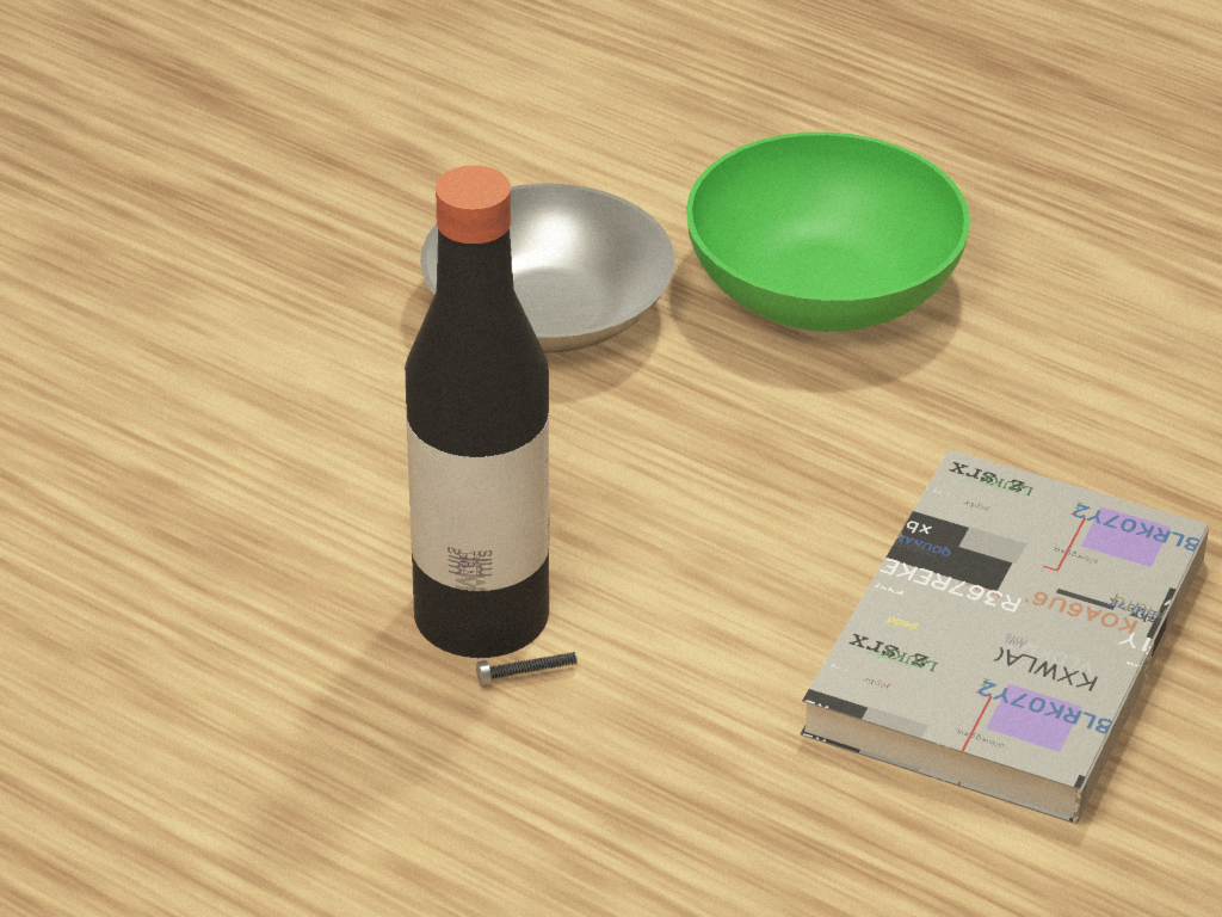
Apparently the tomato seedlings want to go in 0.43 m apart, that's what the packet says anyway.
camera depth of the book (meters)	1.47
